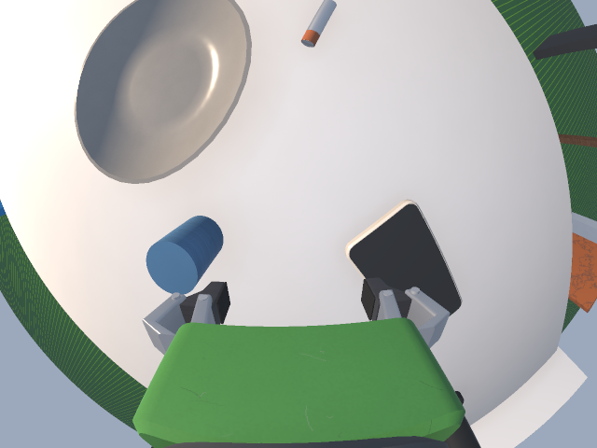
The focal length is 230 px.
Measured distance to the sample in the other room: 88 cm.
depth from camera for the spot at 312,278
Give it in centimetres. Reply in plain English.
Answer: I'd say 18.5 cm.
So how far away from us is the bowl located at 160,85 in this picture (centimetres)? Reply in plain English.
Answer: It's 13.4 cm away.
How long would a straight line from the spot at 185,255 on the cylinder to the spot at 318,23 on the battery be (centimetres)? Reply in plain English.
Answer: Somewhere around 17.3 cm.
